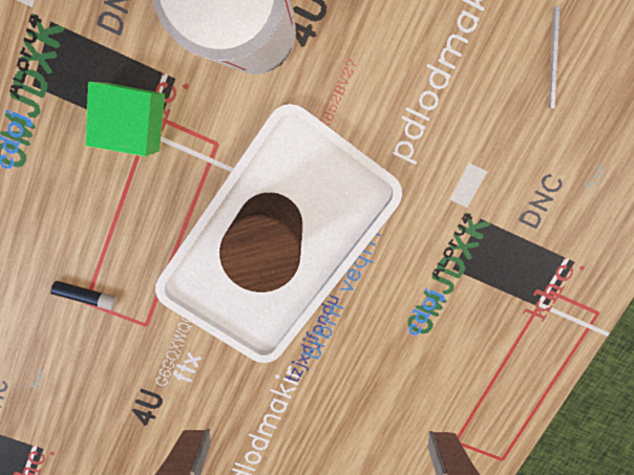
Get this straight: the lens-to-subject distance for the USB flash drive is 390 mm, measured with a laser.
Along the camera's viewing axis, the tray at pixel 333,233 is 353 mm out.
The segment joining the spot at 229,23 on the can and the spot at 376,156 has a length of 169 mm.
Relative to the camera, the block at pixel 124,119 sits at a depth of 304 mm.
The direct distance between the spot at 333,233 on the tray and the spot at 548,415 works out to 243 mm.
